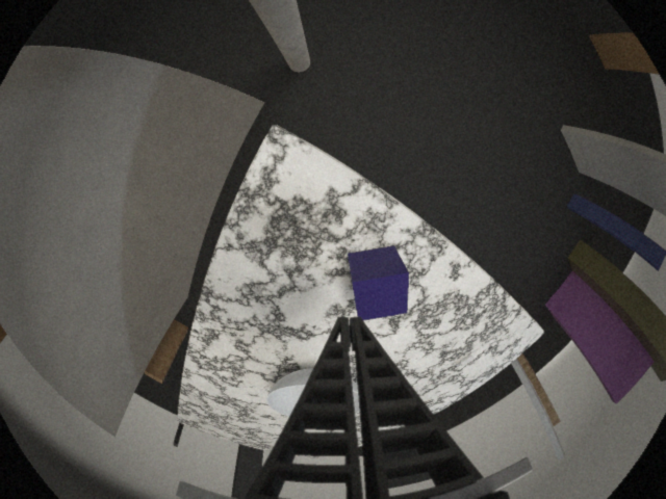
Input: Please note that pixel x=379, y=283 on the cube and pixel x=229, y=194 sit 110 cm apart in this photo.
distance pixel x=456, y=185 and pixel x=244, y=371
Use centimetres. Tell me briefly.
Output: Straight line: 127.6 cm.
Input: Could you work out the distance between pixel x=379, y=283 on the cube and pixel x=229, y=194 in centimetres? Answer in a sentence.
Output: I get 110 cm.
